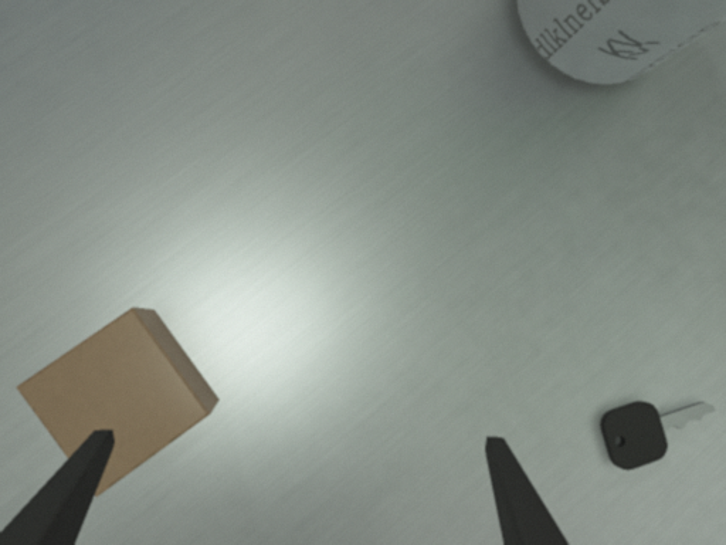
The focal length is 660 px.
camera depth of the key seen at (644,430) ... 24.2 centimetres
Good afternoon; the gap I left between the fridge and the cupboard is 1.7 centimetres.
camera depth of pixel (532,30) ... 24.2 centimetres
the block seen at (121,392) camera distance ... 18.5 centimetres
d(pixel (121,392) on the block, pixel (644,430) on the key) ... 18.2 centimetres
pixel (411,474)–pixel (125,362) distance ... 10.7 centimetres
